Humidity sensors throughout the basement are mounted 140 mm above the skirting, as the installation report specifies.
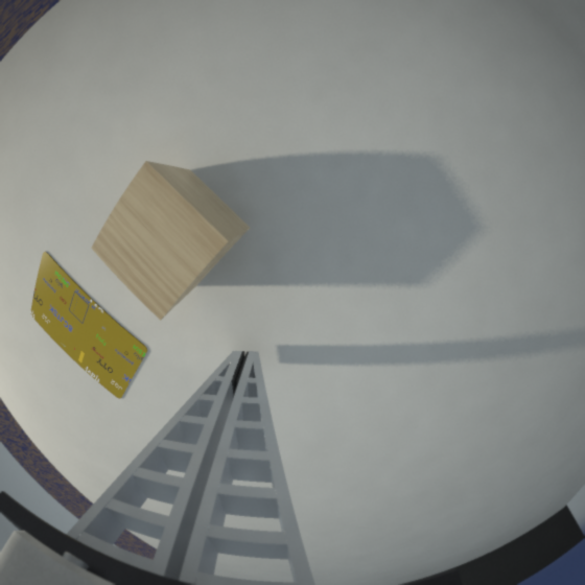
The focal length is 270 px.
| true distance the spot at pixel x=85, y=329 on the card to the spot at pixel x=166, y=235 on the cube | 102 mm. |
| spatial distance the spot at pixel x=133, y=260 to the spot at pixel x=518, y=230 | 162 mm. |
